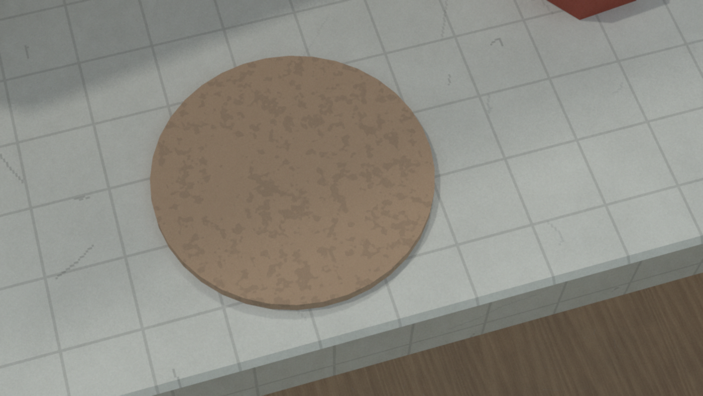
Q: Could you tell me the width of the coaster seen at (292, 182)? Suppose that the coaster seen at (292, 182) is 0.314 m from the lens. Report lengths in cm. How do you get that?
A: Depth = 31.4 cm, as given
Opposite edges: (149, 178), (433, 187)
Apparent size = √((433 − 149)² + (187 − 178)²) = 284 px
Focal length ≈ 1260 px
Real size = depth × apparent size / focal length = 31.4 × 284 / 1260 = 7.1 cm
